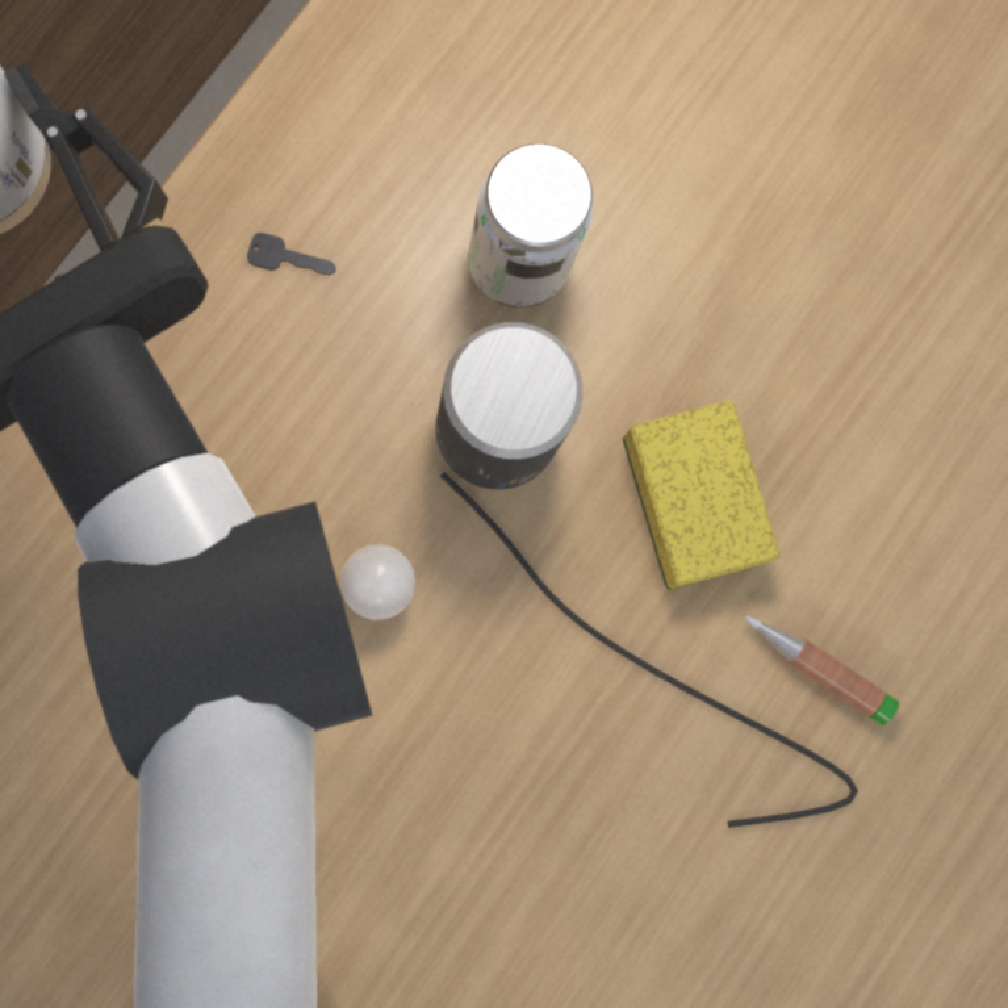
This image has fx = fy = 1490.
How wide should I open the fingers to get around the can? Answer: 7.1 cm.
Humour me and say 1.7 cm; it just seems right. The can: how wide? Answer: 7.1 cm.
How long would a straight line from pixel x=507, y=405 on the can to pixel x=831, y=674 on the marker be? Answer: 25.3 cm.
